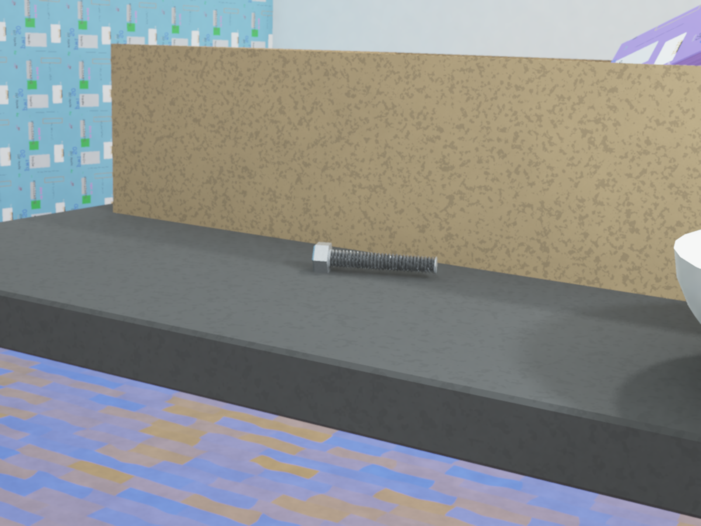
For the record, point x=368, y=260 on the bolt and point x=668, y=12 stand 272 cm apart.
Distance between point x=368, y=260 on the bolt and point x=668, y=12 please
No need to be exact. 272 cm
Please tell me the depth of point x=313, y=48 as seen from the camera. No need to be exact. Around 389 cm
